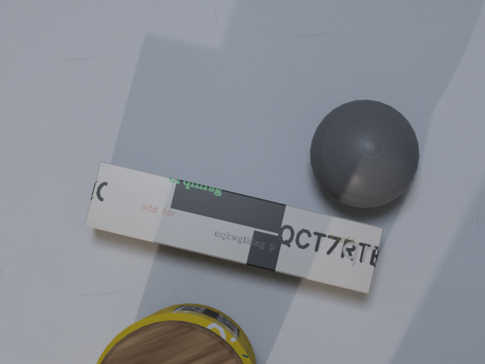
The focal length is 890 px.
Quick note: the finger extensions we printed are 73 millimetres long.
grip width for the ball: 65 millimetres
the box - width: 41 millimetres
